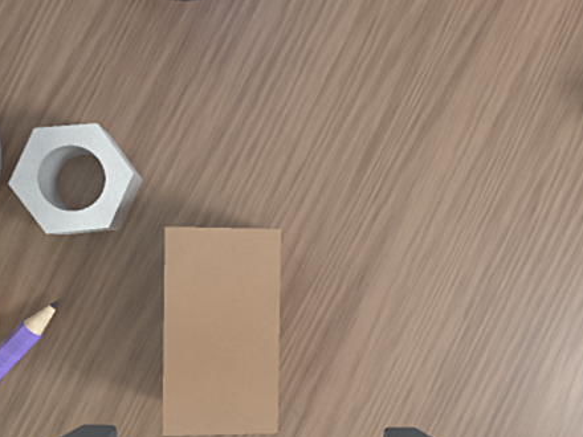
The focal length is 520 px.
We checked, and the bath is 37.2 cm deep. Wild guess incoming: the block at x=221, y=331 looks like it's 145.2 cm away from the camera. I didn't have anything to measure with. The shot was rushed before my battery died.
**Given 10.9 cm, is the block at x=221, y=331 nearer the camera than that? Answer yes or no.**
No.

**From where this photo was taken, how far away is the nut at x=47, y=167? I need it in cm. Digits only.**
16.4

